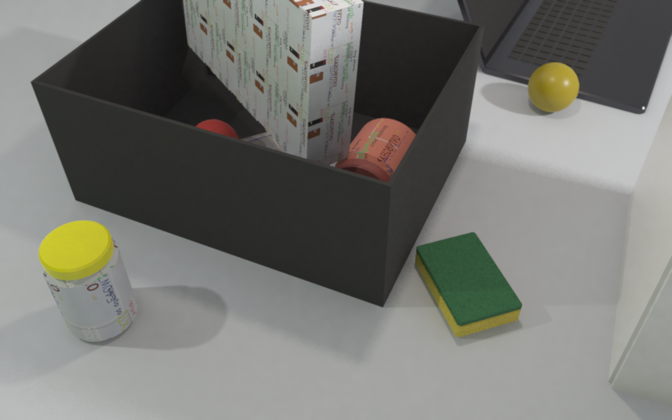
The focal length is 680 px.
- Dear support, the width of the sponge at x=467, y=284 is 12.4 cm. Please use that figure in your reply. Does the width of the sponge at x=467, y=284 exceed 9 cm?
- yes
